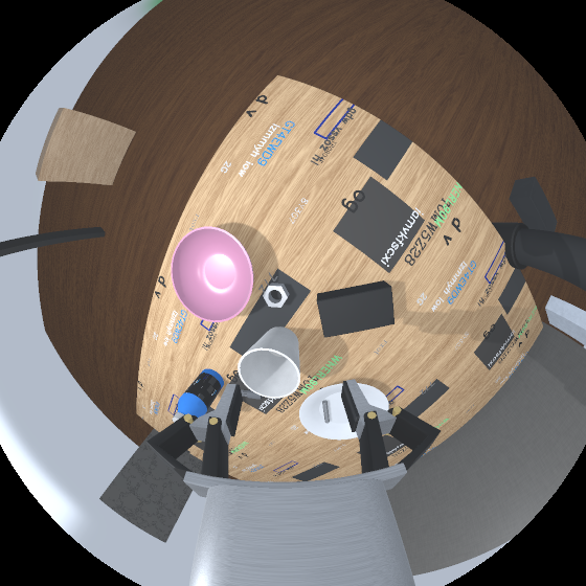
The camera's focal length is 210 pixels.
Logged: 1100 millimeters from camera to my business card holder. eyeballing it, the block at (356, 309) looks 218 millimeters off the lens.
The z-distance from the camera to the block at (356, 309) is 260 millimeters.
